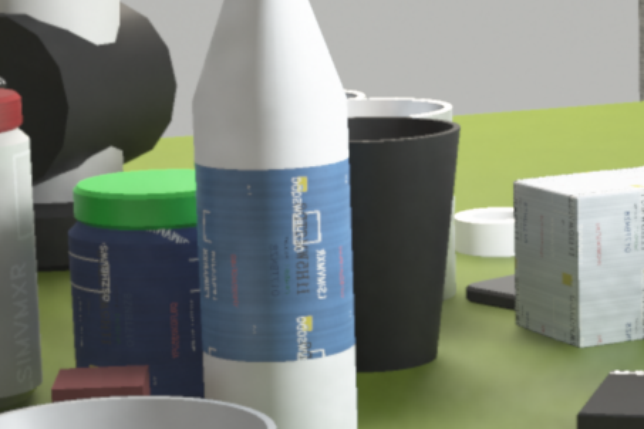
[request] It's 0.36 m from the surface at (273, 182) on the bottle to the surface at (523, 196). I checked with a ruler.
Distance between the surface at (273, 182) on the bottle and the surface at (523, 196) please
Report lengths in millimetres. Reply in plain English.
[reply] I get 360 millimetres.
